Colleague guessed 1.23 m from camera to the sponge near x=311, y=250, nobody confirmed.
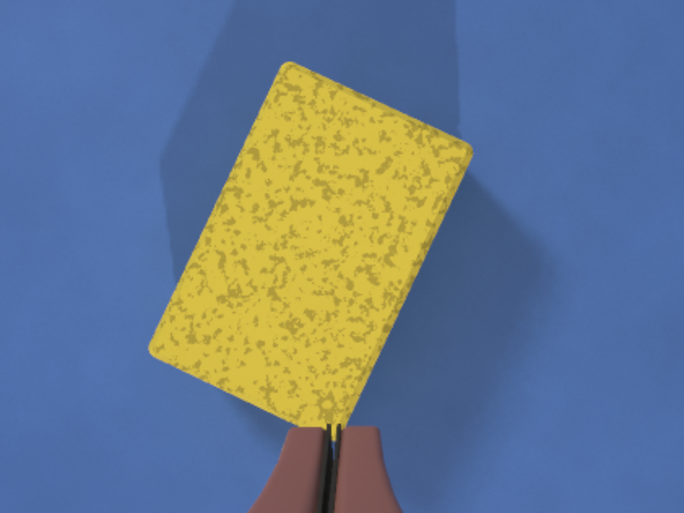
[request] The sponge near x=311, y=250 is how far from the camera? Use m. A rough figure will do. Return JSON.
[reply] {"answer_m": 0.18}
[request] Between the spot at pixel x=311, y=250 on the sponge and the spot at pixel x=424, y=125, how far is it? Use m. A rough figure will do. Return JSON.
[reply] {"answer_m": 0.04}
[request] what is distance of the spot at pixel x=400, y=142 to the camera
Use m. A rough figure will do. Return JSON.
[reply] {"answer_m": 0.18}
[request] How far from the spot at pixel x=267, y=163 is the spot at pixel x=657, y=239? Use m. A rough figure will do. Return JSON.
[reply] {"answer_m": 0.12}
